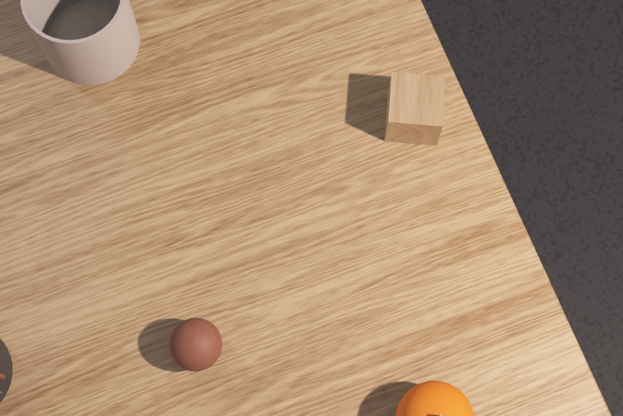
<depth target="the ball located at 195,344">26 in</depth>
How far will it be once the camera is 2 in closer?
24 in.
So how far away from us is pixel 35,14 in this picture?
About 28.5 in.
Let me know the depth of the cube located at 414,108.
About 27.8 in.
